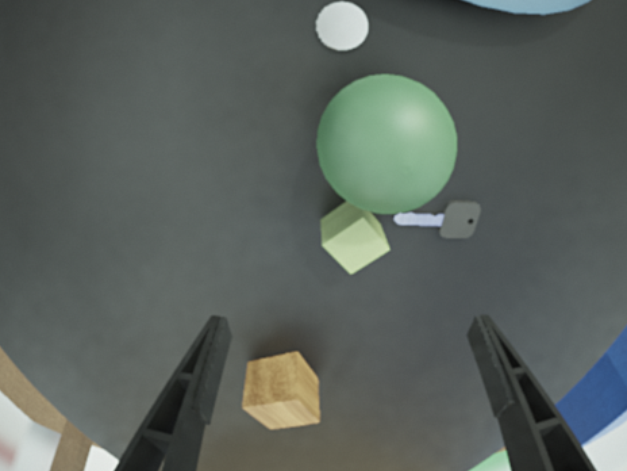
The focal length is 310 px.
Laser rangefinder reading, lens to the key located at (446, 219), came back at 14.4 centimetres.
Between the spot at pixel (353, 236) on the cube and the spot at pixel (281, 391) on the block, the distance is 11.5 centimetres.
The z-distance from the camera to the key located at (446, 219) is 14.4 centimetres.
